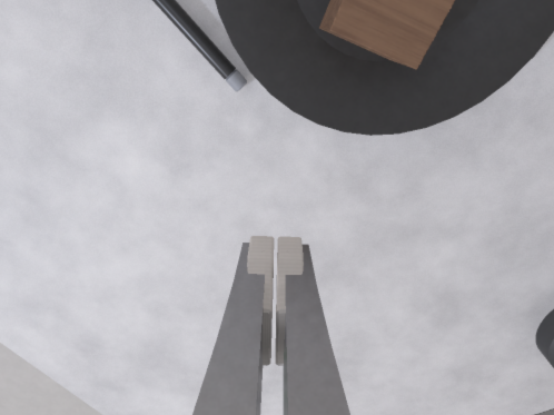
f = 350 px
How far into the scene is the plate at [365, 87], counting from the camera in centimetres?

Depth: 21 cm.

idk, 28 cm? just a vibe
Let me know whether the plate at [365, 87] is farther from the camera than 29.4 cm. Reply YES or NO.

NO

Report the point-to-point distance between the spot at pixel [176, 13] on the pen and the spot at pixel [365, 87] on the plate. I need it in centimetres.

11.7 cm

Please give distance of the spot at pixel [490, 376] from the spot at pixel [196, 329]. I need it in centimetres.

approx 29 cm

